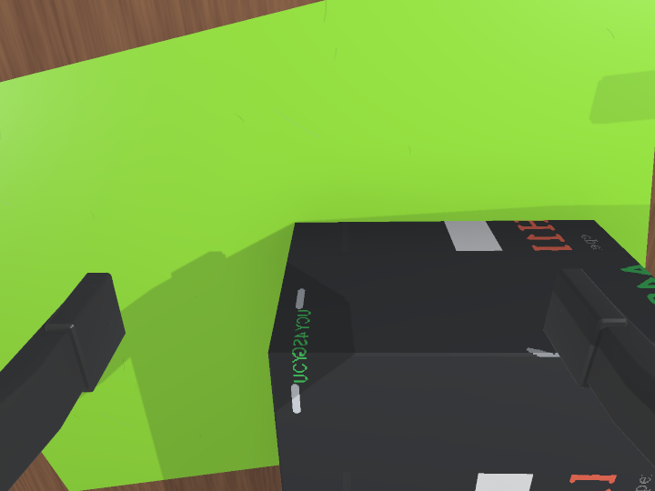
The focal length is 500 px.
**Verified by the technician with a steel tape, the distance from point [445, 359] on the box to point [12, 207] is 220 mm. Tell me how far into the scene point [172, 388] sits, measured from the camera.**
300 mm

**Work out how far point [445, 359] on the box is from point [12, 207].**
220 mm

